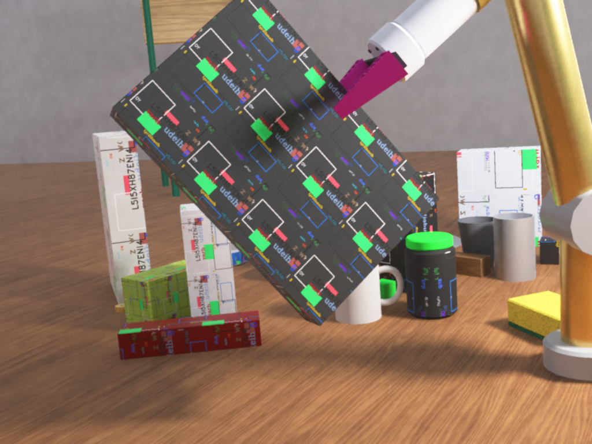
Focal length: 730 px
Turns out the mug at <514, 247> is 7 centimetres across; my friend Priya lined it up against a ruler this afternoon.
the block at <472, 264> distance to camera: 137 centimetres.
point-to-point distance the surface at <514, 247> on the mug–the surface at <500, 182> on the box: 30 centimetres.
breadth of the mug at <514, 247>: 7 centimetres.
